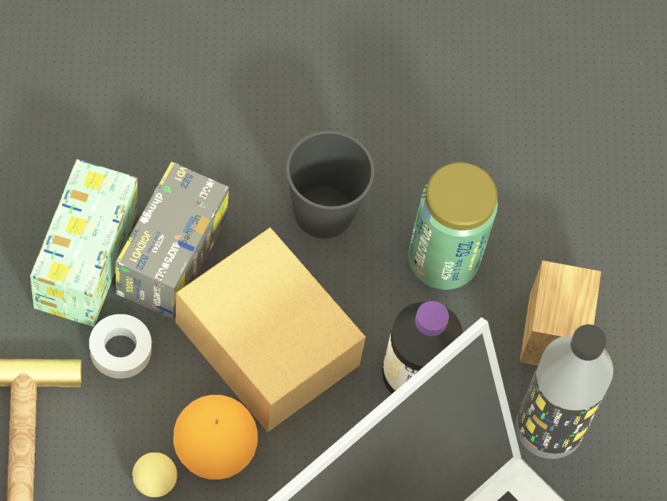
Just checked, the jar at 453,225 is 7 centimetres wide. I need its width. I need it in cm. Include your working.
Actual span ≈ 7.0 cm (given)
No estimate is needed, so the answer is 7.0 cm.
